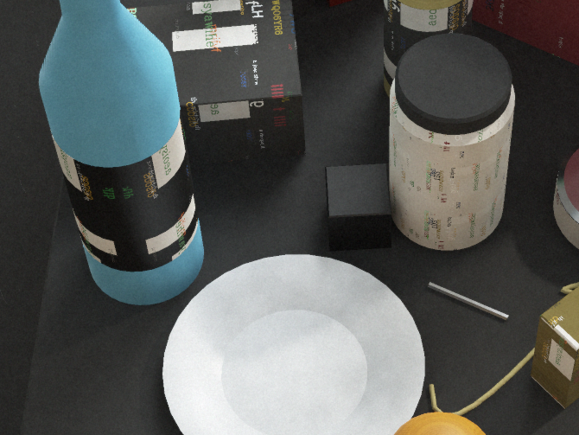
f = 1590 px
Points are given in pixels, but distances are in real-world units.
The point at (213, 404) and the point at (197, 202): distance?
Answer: about 15.8 cm
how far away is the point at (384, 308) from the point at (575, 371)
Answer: about 13.2 cm
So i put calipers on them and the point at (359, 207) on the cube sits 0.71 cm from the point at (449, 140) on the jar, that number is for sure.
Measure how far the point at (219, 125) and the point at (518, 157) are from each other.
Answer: about 20.5 cm
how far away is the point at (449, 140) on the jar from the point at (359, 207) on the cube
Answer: Roughly 9.7 cm. The 0.71 cm figure must have the wrong number or unit.
